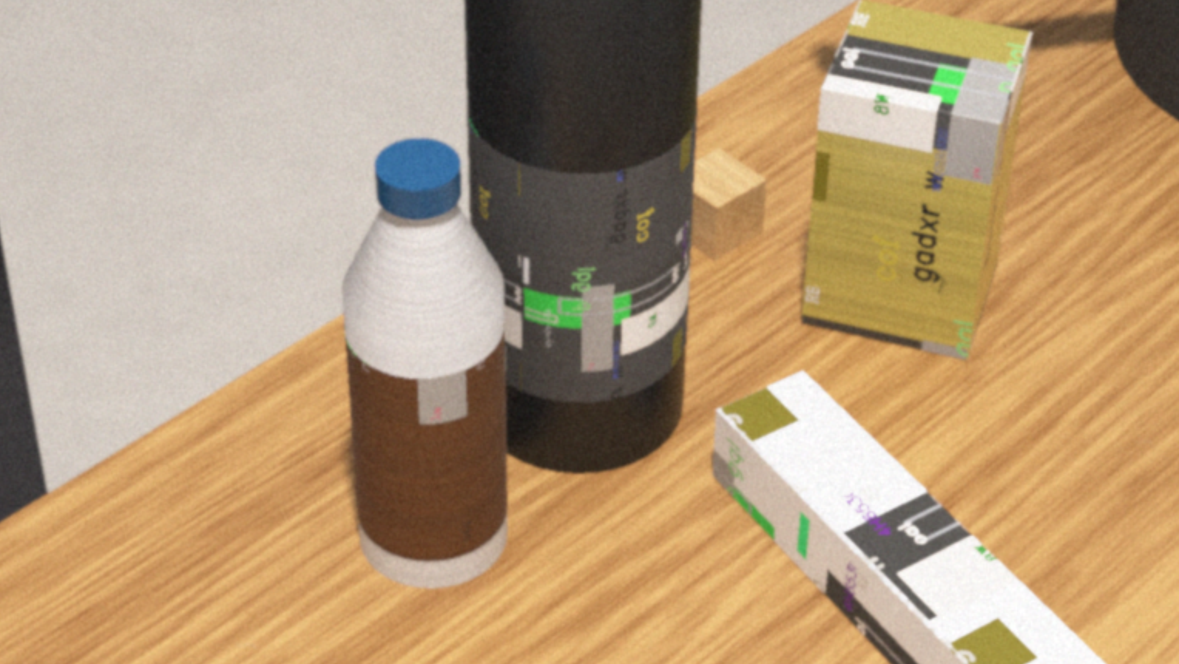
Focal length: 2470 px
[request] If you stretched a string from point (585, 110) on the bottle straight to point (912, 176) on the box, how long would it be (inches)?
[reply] A string stretched from point (585, 110) on the bottle to point (912, 176) on the box would measure 7.1 inches.
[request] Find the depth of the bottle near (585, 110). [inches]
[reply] The range from the camera to the bottle near (585, 110) is 35.1 inches.
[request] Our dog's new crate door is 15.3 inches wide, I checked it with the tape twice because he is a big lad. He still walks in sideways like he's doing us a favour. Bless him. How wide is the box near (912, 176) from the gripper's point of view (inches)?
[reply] For the box near (912, 176), the width is 3.1 inches.
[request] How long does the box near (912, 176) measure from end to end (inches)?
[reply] The overall length of the box near (912, 176) works out to 5.6 inches.
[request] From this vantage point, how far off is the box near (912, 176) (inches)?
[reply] In camera coordinates, the box near (912, 176) has a depth of 39.9 inches.
